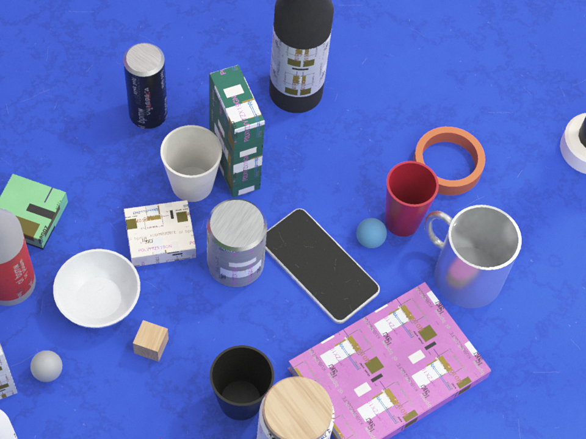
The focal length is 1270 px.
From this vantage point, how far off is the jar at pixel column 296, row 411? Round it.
The camera is 142 cm from the jar at pixel column 296, row 411.
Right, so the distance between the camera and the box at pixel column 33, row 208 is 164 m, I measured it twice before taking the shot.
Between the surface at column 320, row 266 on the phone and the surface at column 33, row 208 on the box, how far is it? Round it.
About 38 cm, straight-line.
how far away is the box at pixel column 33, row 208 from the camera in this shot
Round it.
About 164 cm, going by the photo. Is 164 m a typo?
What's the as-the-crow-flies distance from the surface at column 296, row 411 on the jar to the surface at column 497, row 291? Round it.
Approximately 35 cm.
